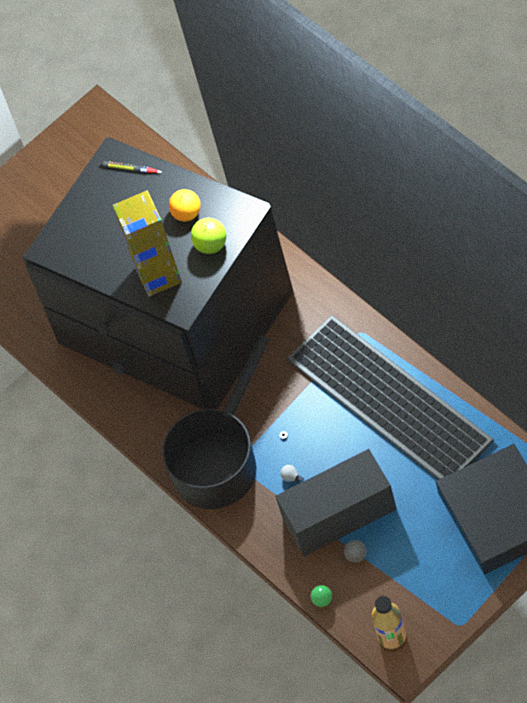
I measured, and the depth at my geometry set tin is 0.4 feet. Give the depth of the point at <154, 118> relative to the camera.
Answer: 23.4 feet
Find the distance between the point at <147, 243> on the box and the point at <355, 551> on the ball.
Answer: 2.3 feet
